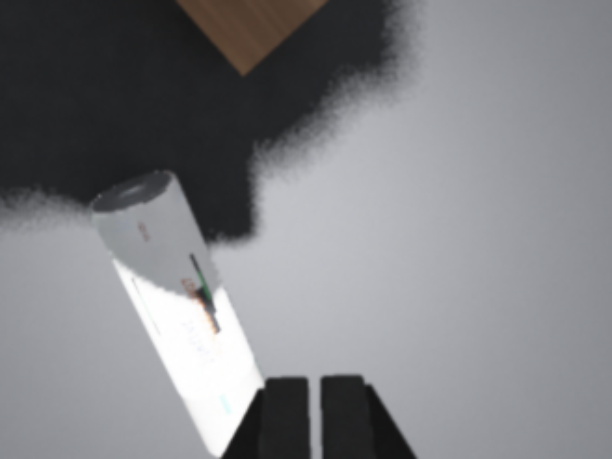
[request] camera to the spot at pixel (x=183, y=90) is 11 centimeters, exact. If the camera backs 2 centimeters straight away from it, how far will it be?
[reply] 13 centimeters
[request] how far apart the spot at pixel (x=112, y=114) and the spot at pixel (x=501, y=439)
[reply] 11 centimeters
